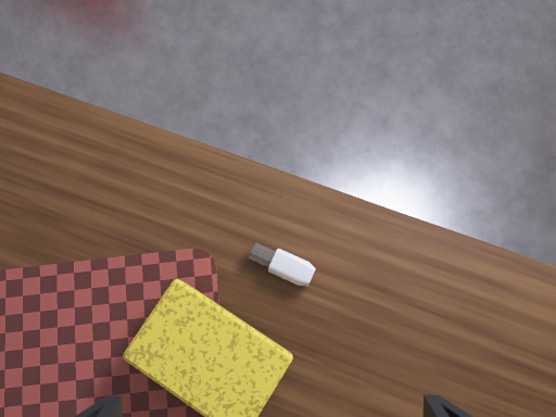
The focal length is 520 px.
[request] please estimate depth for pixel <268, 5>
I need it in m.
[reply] 1.433
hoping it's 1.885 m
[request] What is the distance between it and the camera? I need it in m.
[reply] 1.433
